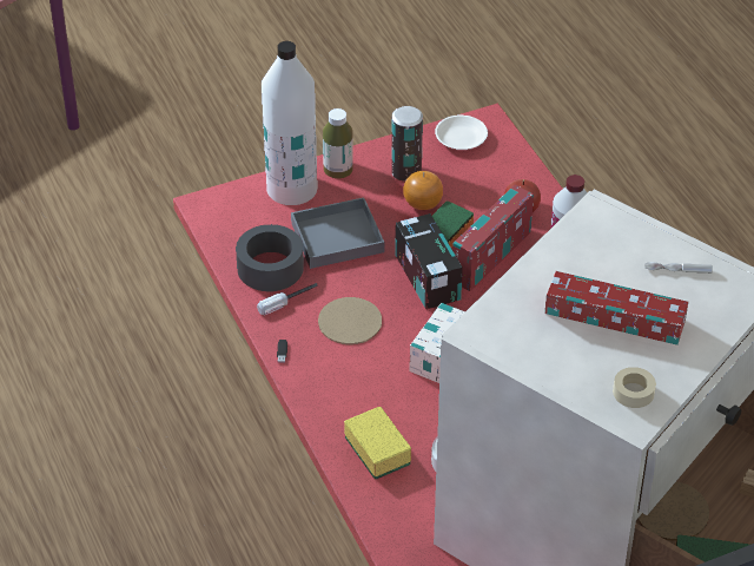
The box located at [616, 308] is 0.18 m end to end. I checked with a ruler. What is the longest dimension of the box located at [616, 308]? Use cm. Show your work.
Physical size ≈ 18.0 cm (your figure)
So the length is 18.0 cm.
